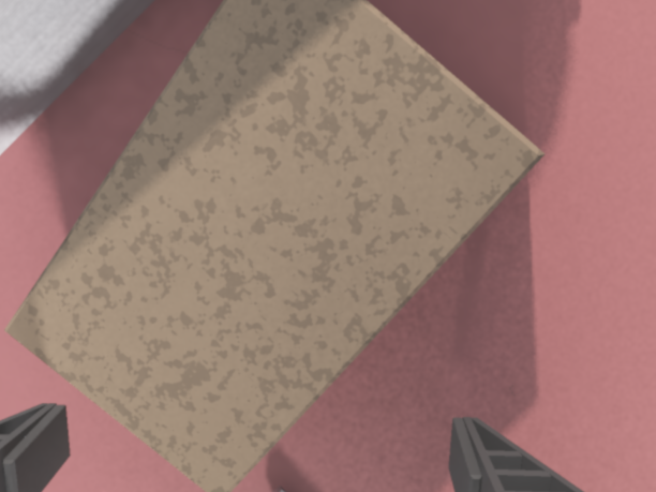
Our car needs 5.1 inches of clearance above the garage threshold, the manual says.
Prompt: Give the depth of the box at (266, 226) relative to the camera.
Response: 4 inches

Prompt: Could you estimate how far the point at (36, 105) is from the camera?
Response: 5 inches

